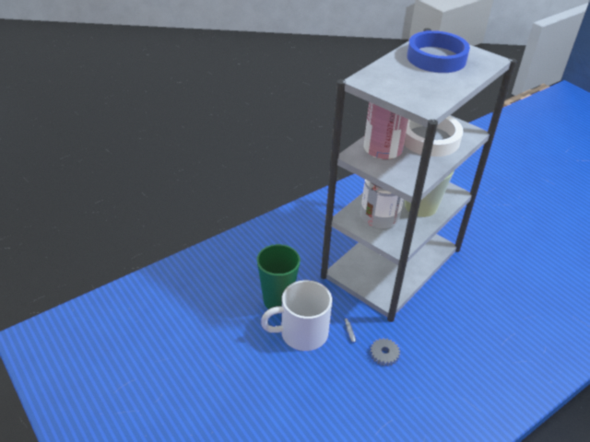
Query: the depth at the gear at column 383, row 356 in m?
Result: 1.02 meters
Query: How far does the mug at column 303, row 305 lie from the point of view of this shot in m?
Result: 1.079 meters
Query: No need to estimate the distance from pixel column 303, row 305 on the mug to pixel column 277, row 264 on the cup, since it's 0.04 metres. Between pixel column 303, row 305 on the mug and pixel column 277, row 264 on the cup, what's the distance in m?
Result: 0.04 meters
